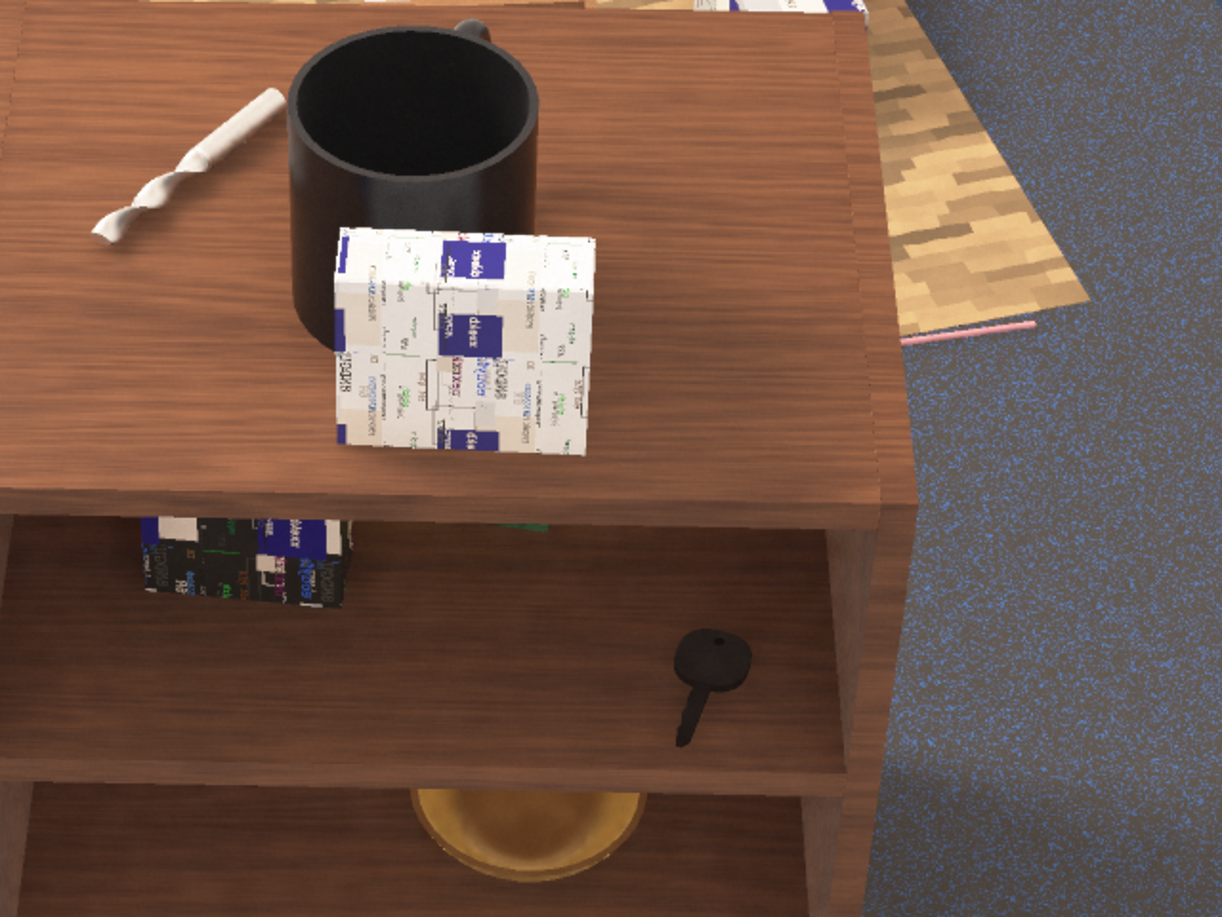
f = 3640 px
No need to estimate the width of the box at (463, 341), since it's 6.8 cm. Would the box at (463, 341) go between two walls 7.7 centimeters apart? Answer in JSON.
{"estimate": true}

